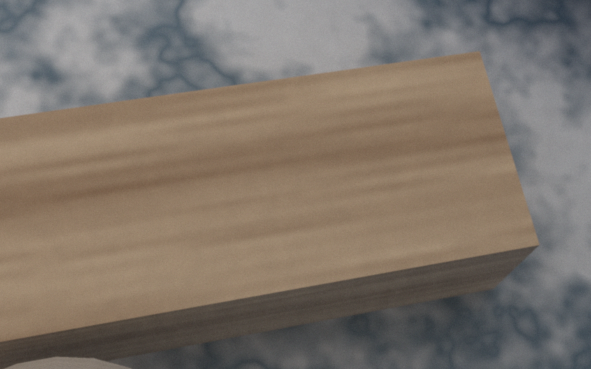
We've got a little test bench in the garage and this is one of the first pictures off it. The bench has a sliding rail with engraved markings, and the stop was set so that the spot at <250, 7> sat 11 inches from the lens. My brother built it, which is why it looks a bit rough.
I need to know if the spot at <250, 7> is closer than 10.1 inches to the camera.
no

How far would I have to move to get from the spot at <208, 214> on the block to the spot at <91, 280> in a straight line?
around 1 inch

